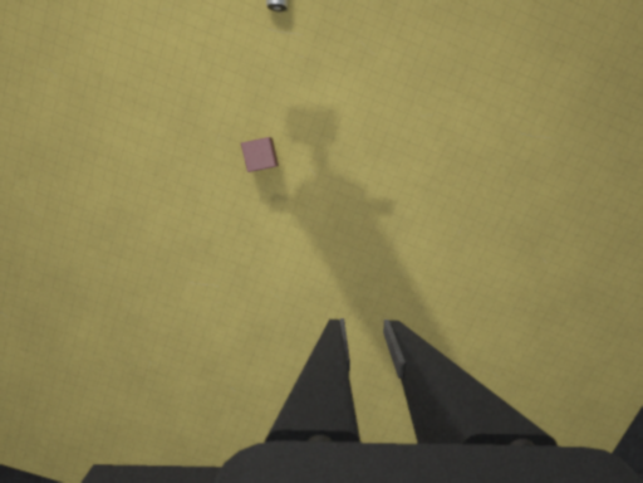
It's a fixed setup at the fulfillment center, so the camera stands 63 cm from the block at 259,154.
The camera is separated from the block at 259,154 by 63 cm.
